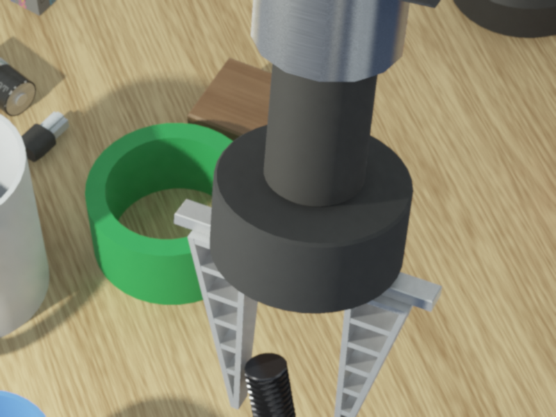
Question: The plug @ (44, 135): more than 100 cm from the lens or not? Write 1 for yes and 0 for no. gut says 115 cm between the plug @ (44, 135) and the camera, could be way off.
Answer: 1

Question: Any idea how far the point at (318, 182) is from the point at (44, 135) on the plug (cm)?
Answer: Straight-line distance, the point at (44, 135) on the plug to the point at (318, 182): 48 cm.

